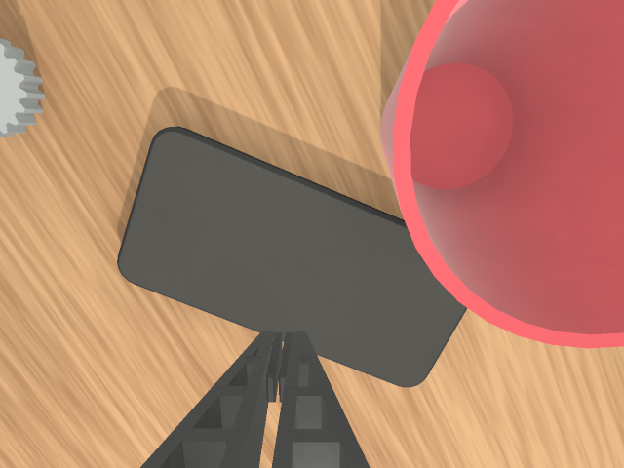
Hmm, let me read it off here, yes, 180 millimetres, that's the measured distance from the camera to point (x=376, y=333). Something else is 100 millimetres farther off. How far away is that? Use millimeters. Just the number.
280
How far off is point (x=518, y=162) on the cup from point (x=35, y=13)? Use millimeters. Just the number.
199
